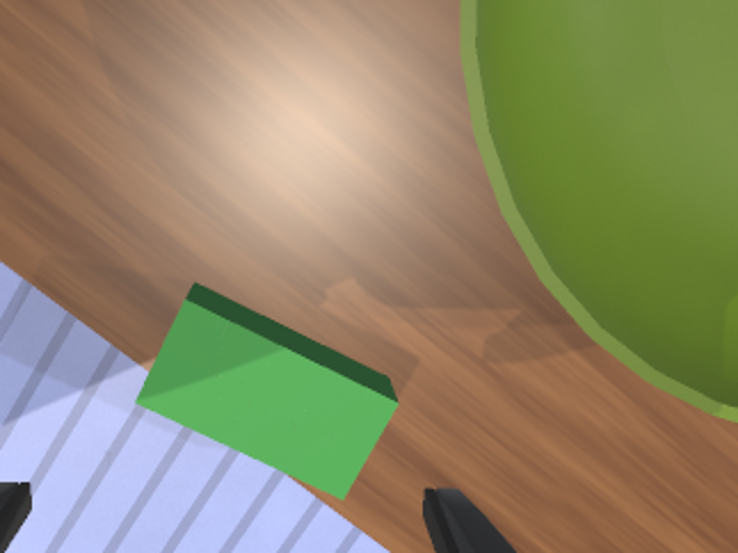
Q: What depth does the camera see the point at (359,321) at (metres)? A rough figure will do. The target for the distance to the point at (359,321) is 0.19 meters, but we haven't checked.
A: 0.21
